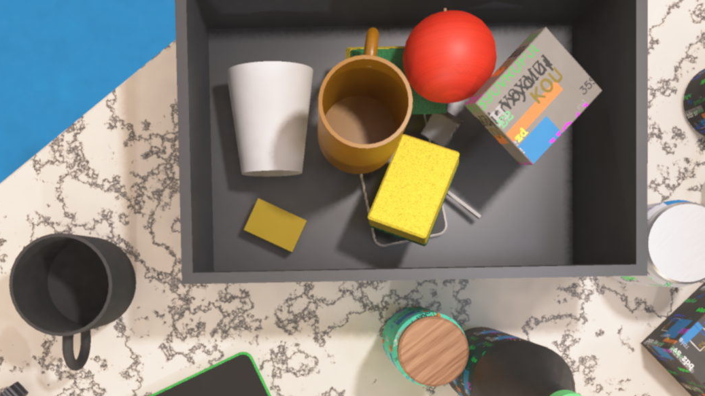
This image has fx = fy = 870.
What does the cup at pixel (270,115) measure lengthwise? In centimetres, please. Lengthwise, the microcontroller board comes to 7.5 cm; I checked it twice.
10.4
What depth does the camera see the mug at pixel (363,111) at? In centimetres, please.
77.9
